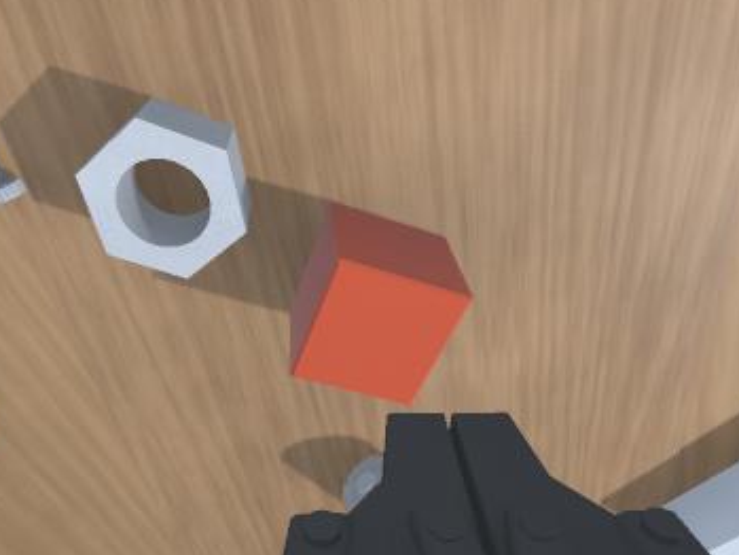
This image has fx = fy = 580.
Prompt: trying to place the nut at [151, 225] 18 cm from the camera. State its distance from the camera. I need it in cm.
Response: 15.9 centimeters

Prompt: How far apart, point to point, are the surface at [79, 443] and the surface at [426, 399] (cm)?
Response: 13.5 centimeters

